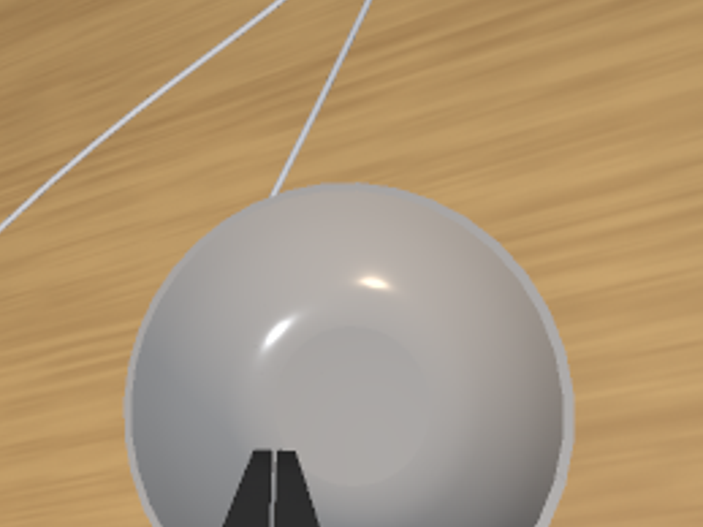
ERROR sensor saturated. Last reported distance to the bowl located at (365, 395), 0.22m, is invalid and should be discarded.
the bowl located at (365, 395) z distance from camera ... 0.252m
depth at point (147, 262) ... 0.289m
